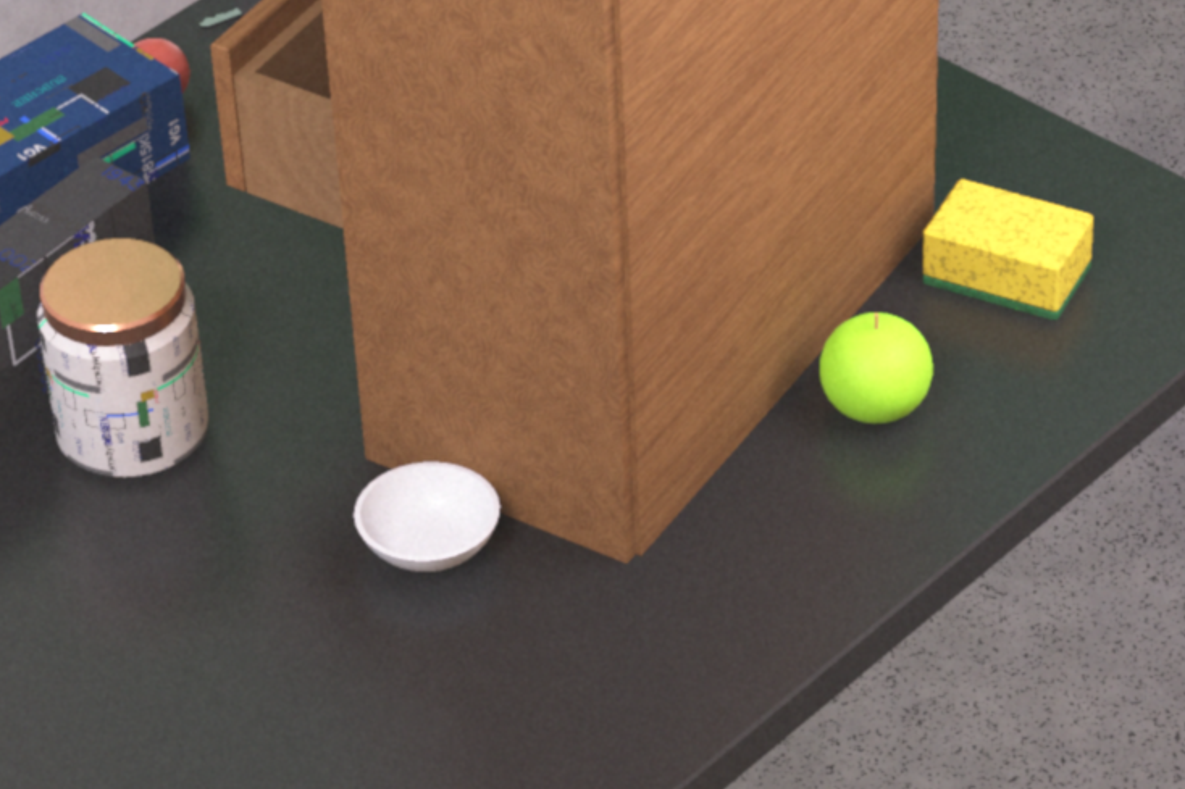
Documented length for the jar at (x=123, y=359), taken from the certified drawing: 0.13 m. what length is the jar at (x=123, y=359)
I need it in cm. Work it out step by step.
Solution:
Actual size = 13.0 cm (from the question)
No estimate is needed, so the answer is 13.0 cm.
